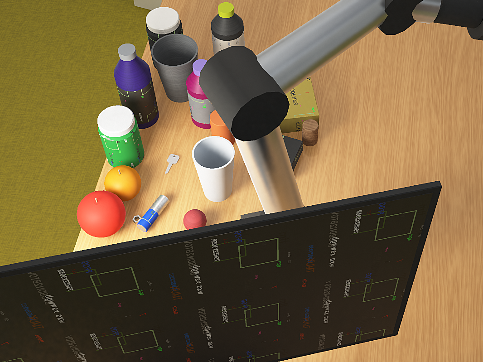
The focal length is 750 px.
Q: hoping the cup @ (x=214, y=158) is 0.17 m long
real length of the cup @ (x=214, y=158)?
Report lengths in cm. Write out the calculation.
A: Distance: about 130.6 cm
Opposite edges: (207, 136), (228, 197)
Size in pixels = sqrt((228 - 207)^2 + (197 - 136)^2) = 65 px
Real size = distance * size in pixels / focal length = 130.6 * 65 / 750 = 11.3 cm
